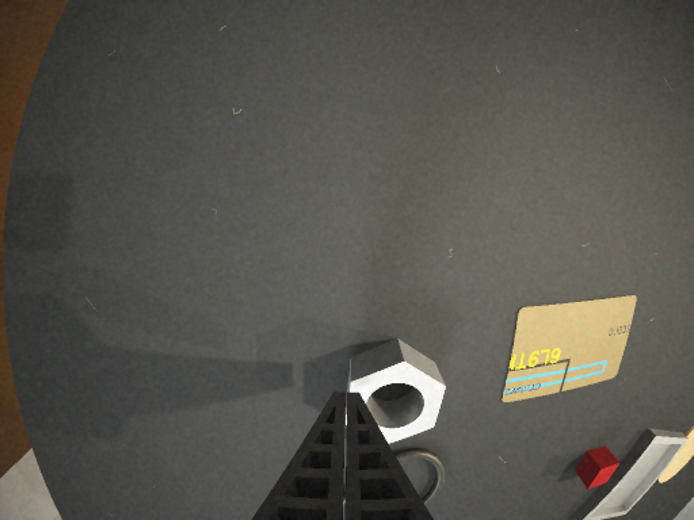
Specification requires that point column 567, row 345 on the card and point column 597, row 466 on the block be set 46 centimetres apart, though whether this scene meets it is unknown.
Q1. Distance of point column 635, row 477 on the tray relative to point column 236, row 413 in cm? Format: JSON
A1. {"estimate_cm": 35}

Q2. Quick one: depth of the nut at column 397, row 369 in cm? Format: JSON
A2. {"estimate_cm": 12}

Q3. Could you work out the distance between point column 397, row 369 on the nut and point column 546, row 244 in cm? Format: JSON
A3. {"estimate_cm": 9}

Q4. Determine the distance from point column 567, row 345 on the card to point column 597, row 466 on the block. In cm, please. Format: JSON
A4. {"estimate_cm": 11}

